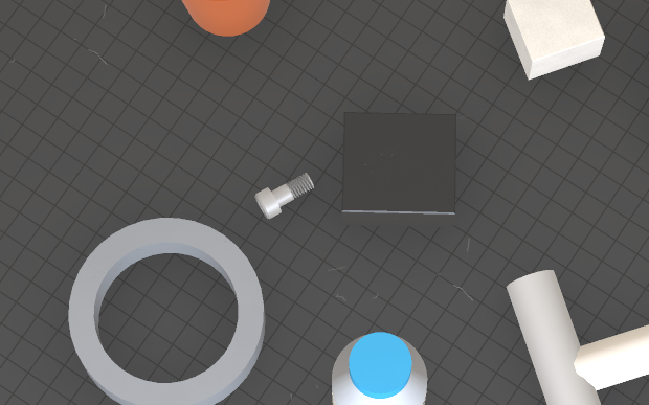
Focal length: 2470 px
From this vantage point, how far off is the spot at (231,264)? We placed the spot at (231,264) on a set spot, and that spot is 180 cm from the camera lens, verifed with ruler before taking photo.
180 cm

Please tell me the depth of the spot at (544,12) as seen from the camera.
183.6 cm

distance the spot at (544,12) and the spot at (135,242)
34.8 cm

